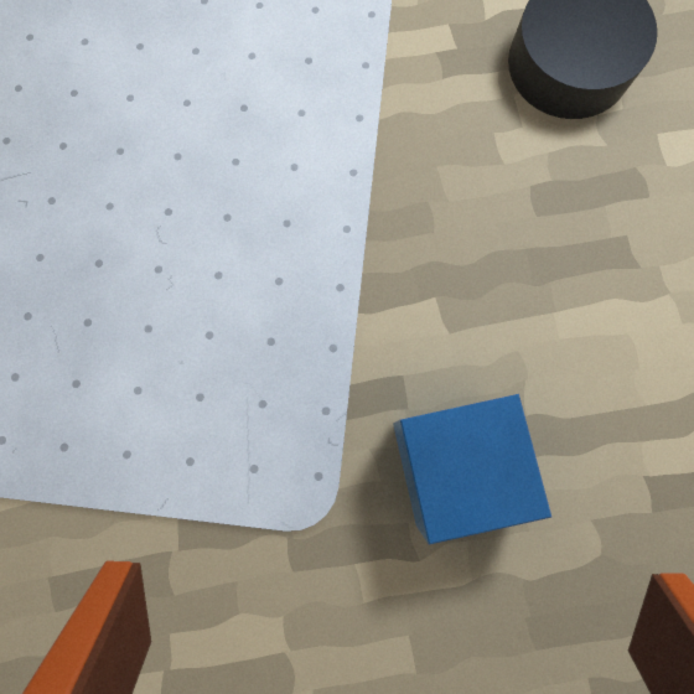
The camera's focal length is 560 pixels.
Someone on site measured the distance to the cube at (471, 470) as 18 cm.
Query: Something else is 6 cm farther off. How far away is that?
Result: 24 cm.
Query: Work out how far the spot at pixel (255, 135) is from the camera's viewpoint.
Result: 24.3 cm.
